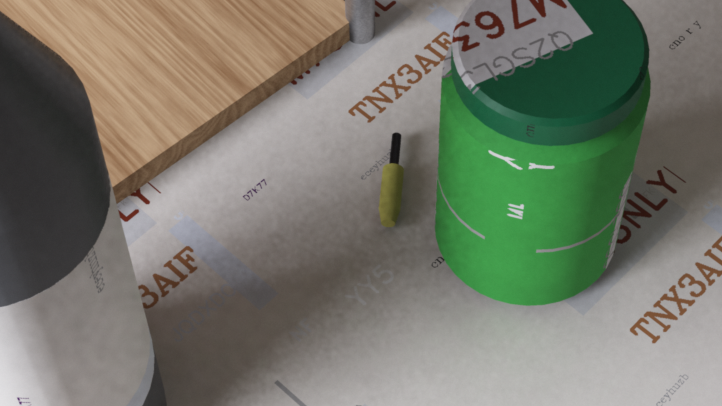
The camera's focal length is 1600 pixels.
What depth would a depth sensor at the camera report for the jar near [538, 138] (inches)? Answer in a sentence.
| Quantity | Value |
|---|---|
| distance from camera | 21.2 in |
The range from the camera to the jar near [538, 138] is 21.2 in.
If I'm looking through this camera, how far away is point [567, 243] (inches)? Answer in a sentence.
Point [567, 243] sits 23.3 in from the camera.
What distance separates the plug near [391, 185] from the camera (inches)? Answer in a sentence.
The depth of the plug near [391, 185] is 25.8 in.
